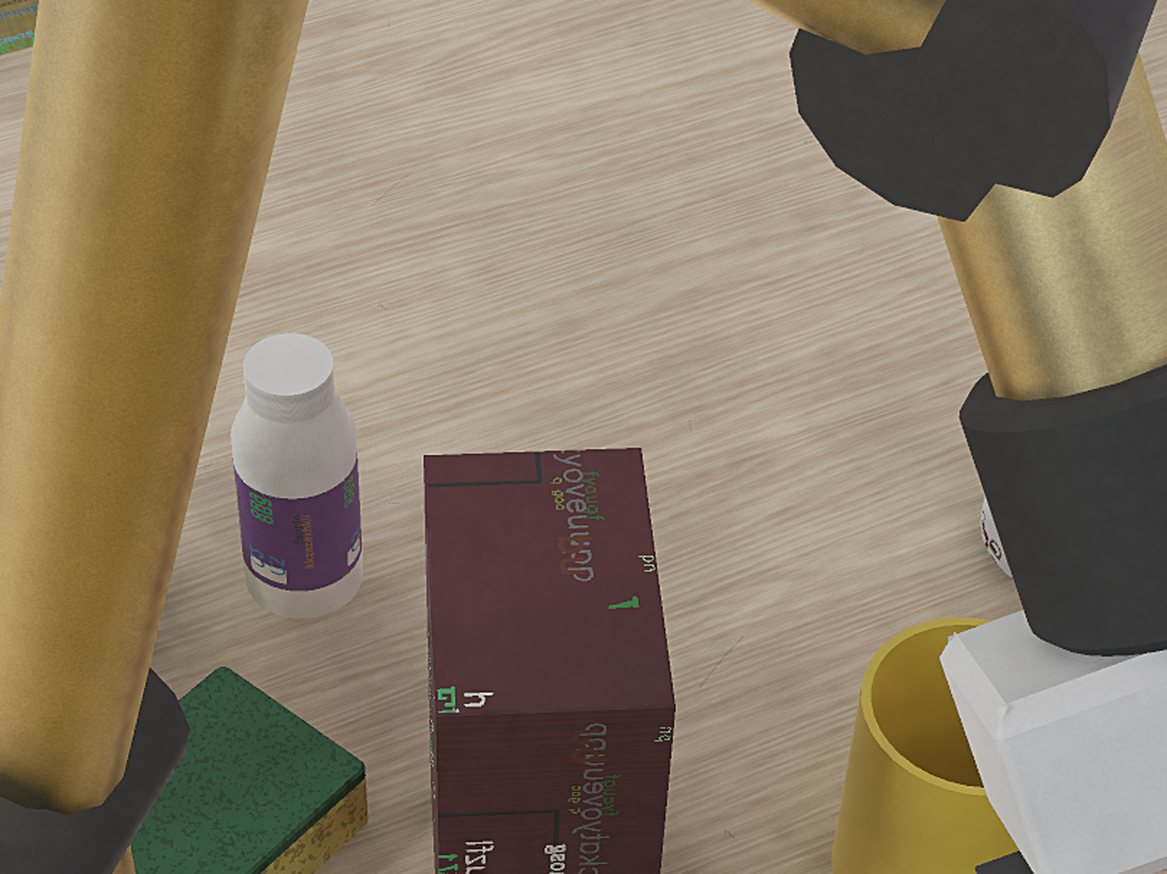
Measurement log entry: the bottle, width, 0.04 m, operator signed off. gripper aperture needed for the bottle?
0.04 m
